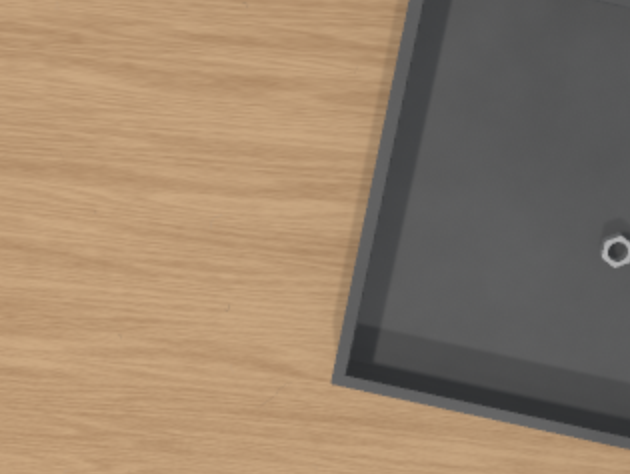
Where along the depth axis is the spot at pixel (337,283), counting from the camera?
~17 in.
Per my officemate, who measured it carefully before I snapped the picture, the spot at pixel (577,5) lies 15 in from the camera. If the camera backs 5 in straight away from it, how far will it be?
20 in.
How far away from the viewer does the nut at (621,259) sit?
~16 in.
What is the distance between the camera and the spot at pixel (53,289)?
~18 in.
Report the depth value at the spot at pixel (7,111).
~17 in.
